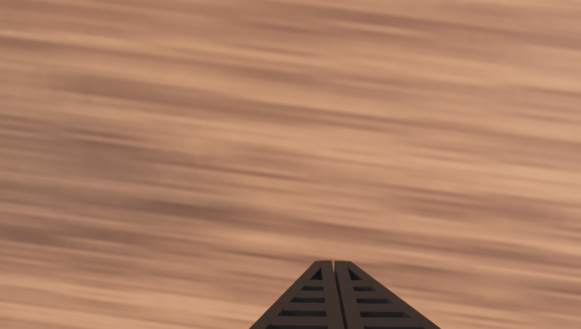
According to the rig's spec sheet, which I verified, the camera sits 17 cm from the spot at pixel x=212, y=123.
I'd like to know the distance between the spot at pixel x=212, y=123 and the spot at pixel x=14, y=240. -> 10.1 cm
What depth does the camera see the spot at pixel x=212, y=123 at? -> 17 cm
